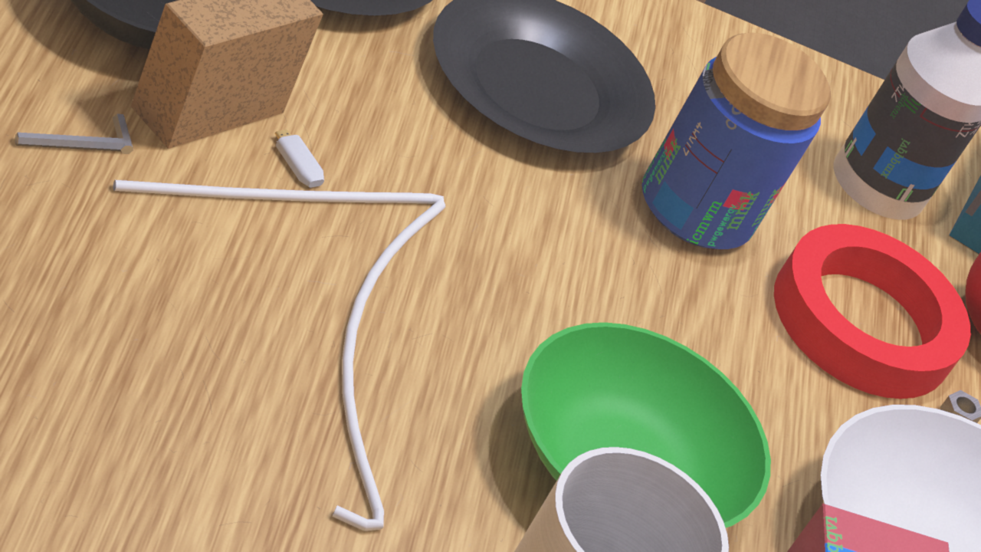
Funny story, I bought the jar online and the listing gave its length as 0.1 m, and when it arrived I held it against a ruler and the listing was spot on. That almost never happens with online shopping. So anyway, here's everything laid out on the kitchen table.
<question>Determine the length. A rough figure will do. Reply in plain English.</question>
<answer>It's 0.1 m long.</answer>
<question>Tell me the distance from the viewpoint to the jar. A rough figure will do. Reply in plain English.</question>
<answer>The camera is 0.97 m from the jar.</answer>
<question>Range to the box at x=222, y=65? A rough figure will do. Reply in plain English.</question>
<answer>It's 0.91 m away.</answer>
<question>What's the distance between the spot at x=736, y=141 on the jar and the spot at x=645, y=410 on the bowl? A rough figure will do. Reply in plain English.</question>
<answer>0.13 m</answer>
